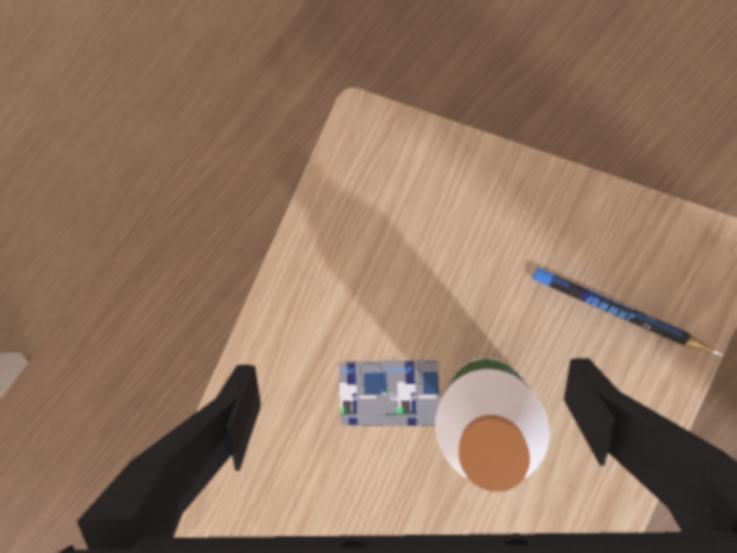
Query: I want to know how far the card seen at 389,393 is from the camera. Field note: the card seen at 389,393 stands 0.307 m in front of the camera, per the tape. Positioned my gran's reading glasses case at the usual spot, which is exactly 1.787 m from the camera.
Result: The answer is 0.307 m.
